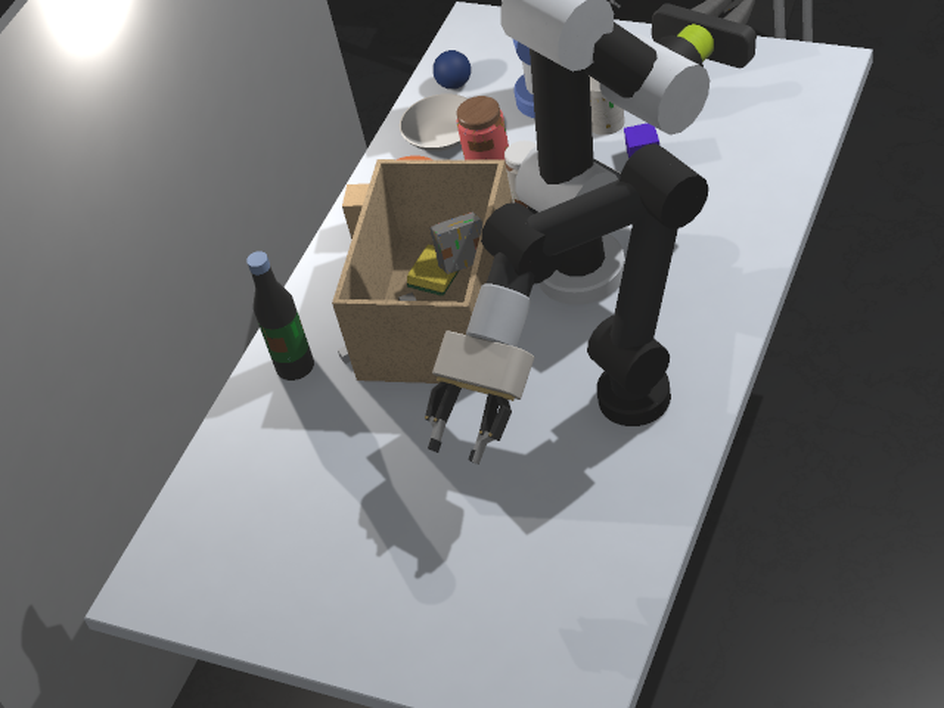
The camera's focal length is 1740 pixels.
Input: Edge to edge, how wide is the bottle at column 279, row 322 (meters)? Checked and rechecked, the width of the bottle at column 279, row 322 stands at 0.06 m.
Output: 0.06 m
